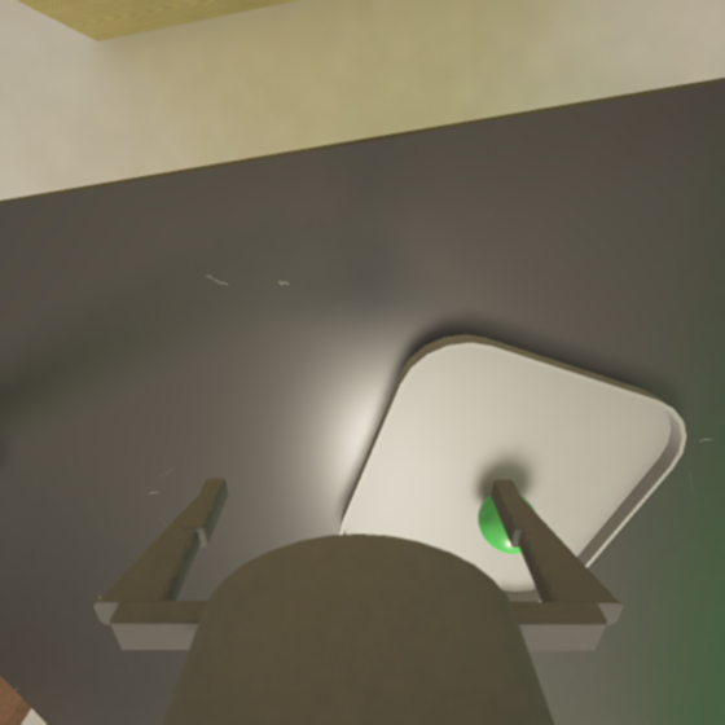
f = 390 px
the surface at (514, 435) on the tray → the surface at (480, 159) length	17 centimeters.
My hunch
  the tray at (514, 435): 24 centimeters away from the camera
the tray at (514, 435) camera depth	26 centimeters.
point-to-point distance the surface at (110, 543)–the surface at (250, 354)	22 centimeters.
